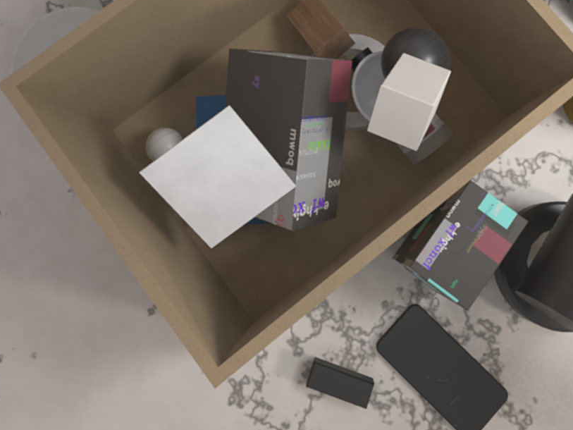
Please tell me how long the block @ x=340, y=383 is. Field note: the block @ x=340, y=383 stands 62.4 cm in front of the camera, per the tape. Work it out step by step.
Depth ≈ 62.4 cm, as given
Edges: (310, 371), (370, 394)
Size in pixels = √((370 − 310)² + (394 − 371)²) = 64 px
Focal length ≈ 590 px
Actual size = depth × size in pixels / focal length = 62.4 × 64 / 590 = 6.8 cm
